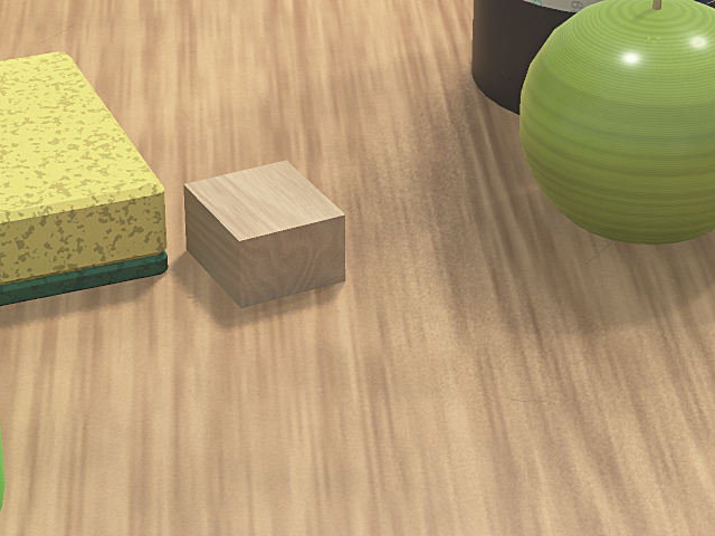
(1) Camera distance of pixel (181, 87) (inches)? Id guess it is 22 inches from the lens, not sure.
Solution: 30
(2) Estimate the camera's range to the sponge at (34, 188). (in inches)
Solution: 25.3
